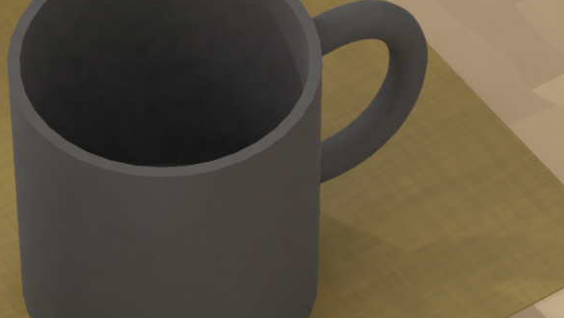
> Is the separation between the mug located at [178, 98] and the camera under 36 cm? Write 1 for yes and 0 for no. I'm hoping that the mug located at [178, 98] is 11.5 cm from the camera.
0
